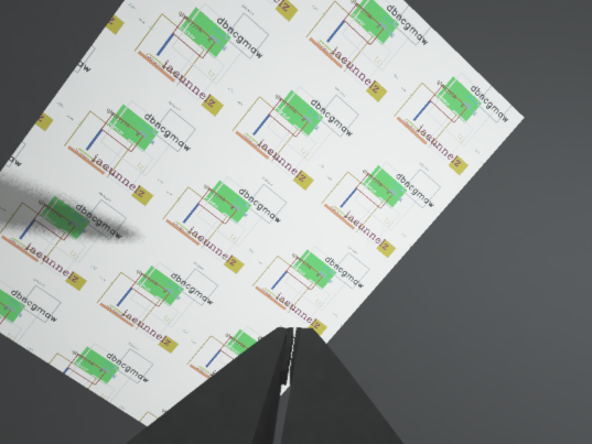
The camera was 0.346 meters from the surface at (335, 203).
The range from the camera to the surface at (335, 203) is 0.346 meters.
